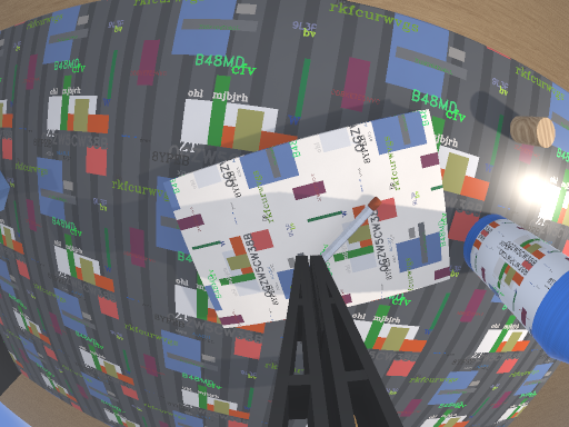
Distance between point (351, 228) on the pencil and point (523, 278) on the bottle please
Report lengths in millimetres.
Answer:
133 mm
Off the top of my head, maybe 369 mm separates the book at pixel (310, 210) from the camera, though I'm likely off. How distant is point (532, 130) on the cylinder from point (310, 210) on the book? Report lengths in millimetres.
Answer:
197 mm
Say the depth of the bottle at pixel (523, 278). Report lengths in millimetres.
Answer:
145 mm
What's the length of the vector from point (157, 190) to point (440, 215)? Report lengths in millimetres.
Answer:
242 mm
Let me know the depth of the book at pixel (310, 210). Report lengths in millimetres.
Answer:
217 mm
